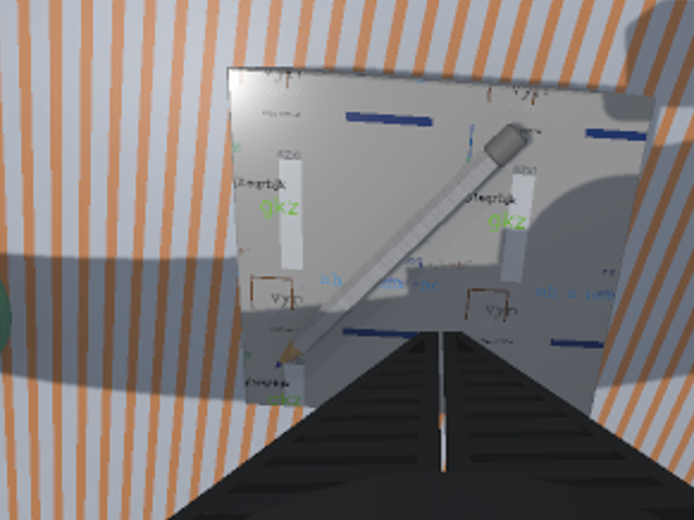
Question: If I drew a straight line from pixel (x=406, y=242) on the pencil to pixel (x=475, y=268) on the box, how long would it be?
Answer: 3 centimetres

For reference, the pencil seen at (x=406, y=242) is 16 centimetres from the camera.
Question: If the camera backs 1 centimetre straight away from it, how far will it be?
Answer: 17 centimetres

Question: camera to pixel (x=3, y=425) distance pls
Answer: 32 centimetres

